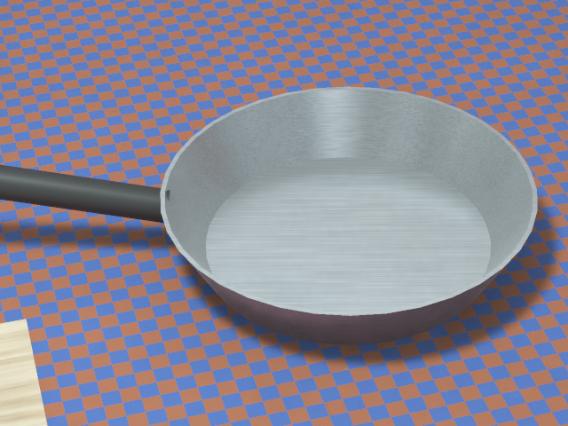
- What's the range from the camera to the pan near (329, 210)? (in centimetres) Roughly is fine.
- 110 centimetres
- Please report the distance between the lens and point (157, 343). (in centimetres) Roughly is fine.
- 101 centimetres
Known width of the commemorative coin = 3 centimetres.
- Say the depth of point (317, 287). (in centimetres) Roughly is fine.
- 104 centimetres
